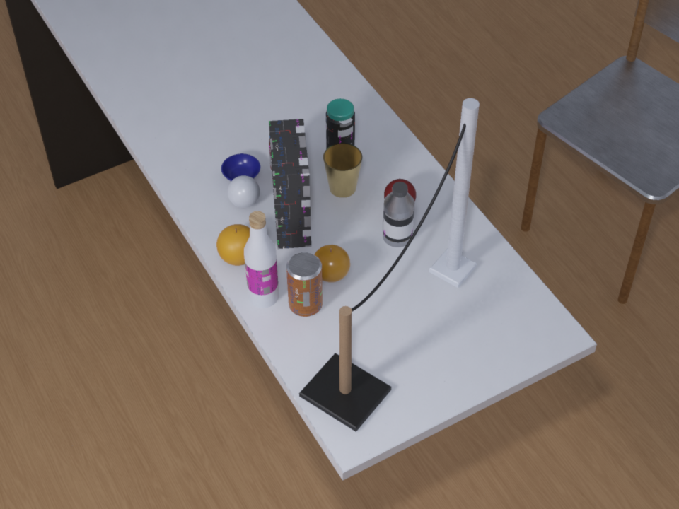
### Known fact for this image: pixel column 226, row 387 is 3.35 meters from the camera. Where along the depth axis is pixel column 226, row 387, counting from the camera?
3.35 meters.

